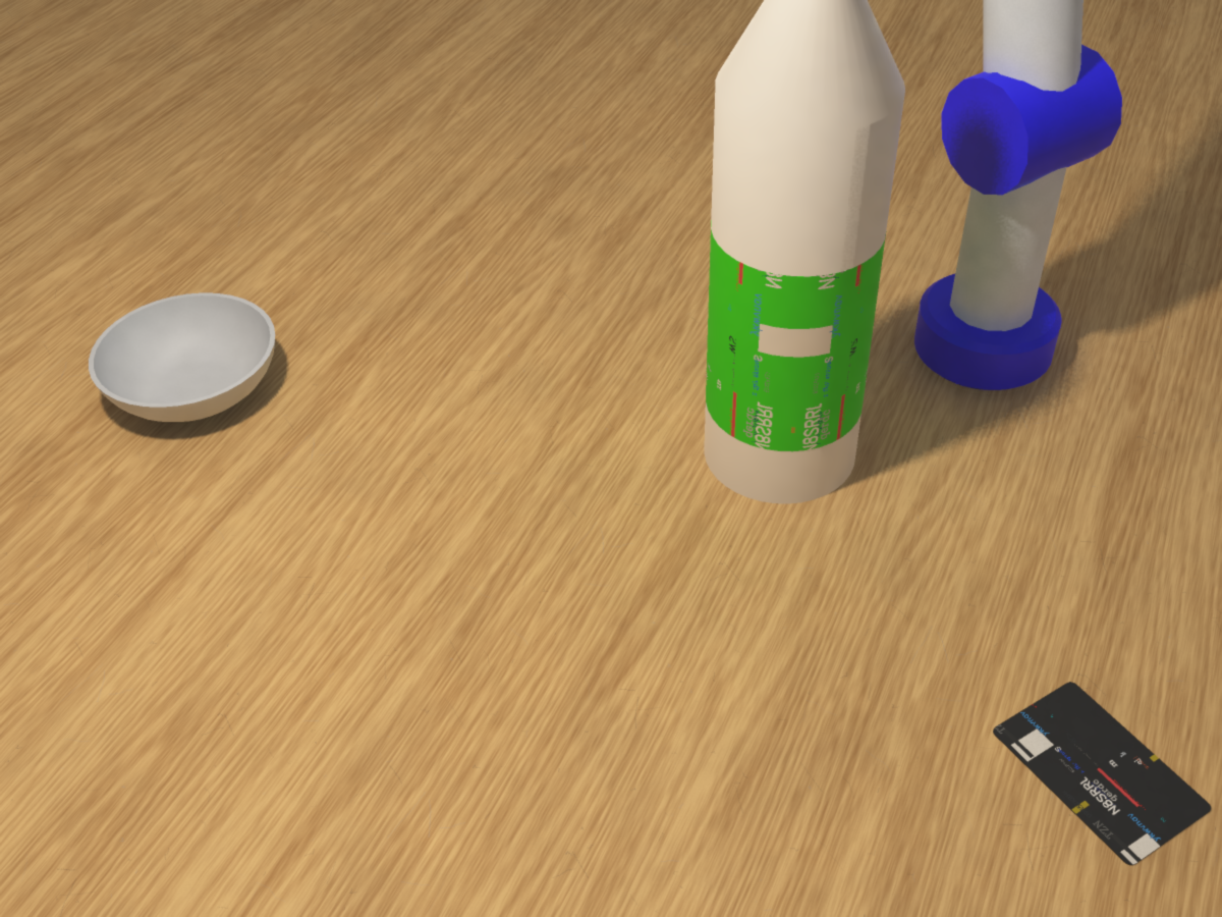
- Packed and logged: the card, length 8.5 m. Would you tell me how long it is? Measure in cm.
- Roughly 8.5 centimeters. The 8.5 m figure must have the wrong number or unit.
